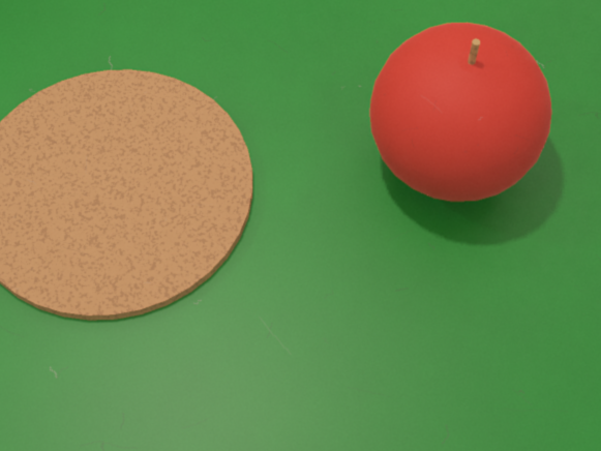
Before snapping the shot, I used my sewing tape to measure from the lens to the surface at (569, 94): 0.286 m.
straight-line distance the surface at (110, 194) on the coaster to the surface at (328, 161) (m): 0.059
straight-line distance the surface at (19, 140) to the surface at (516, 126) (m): 0.133
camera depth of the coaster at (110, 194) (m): 0.267
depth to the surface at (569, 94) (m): 0.286
